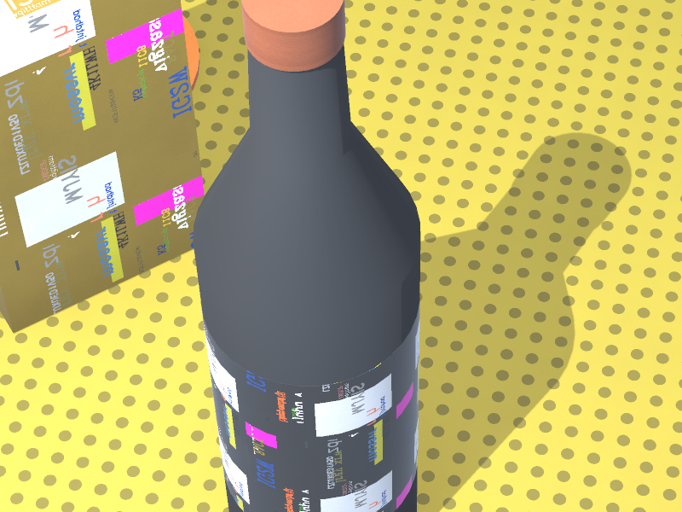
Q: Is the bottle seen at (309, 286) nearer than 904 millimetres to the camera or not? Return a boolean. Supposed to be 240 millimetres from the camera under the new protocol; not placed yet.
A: true
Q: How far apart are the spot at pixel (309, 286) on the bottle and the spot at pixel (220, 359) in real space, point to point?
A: 67 millimetres or so.
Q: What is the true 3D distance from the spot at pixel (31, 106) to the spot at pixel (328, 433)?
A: They're about 179 millimetres apart.
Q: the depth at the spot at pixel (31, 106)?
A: It's 803 millimetres away.
